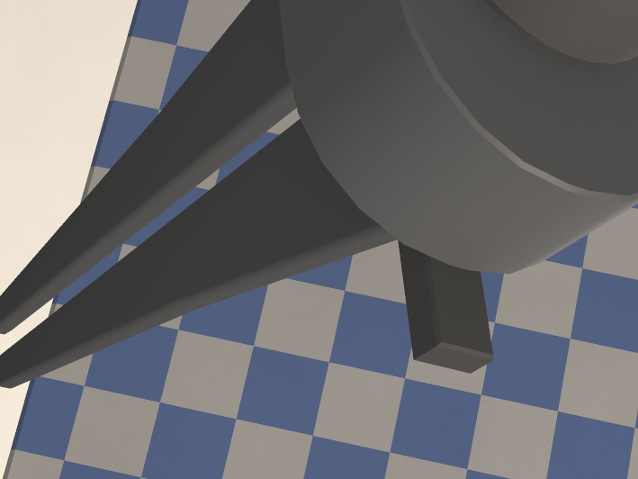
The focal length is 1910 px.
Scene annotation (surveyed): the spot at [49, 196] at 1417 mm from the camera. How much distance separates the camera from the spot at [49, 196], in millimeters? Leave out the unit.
1417

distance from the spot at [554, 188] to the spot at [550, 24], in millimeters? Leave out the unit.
21

